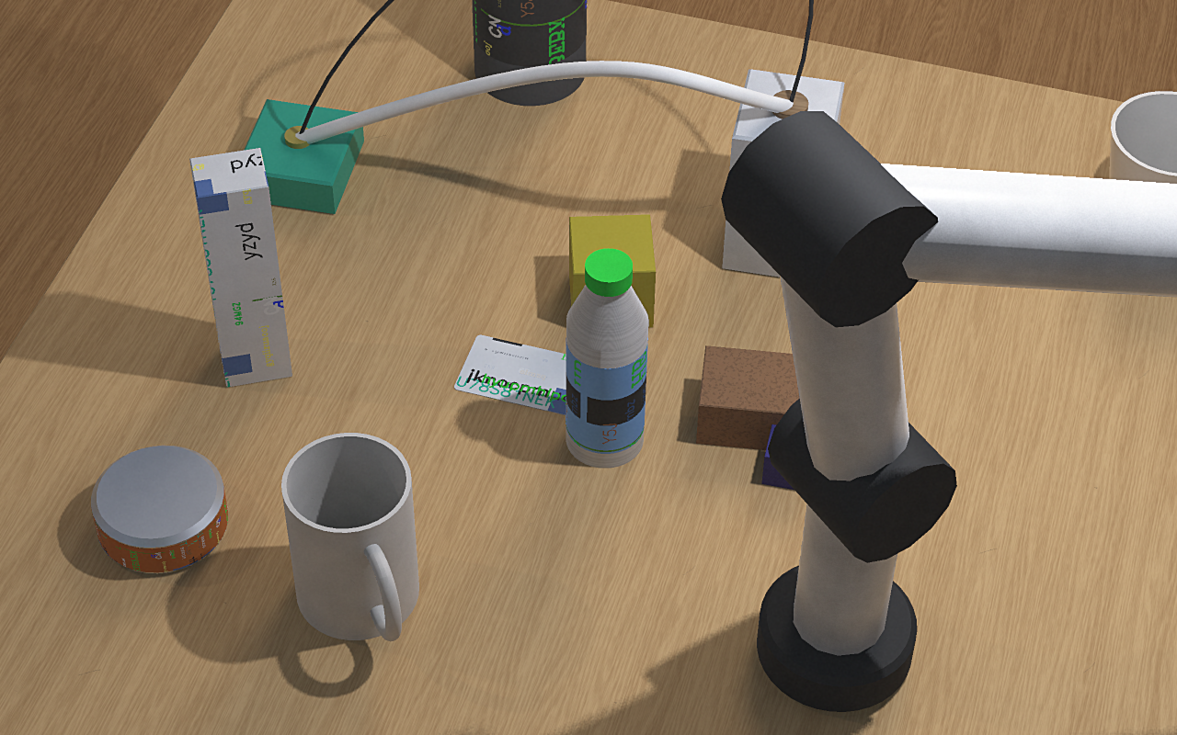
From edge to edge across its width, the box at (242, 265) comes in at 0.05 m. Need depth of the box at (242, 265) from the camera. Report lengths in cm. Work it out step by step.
True size ≈ 5.0 cm (as stated)
Edge pixels: (208, 272), (278, 261)
Size in the image = √((278 − 208)² + (272 − 261)²) = 71 px
Focal length ≈ 2320 px
Distance from the camera = focal length × true size / size in the image = 2320 × 5.0 / 71 = 163.4 cm
